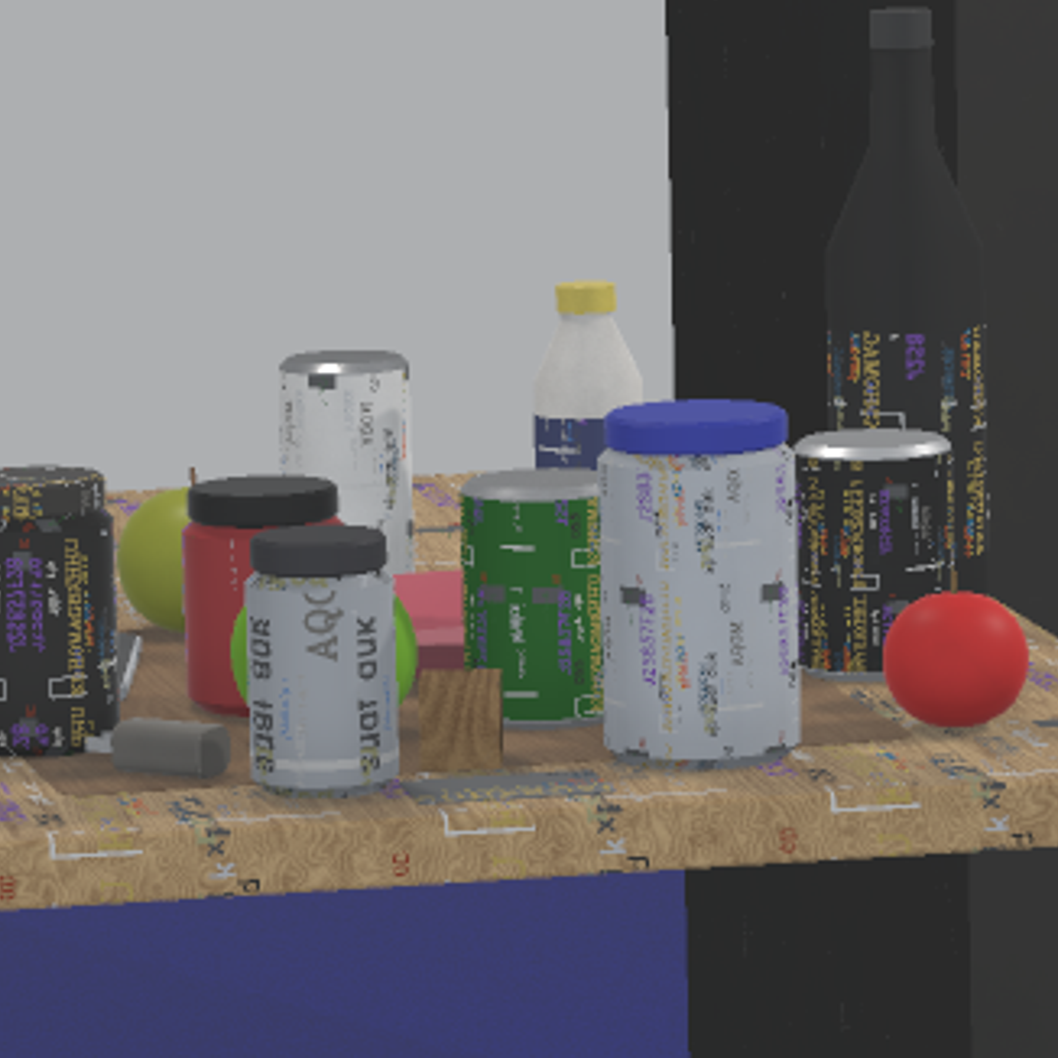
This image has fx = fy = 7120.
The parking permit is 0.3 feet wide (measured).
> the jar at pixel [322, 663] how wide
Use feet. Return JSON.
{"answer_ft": 0.2}
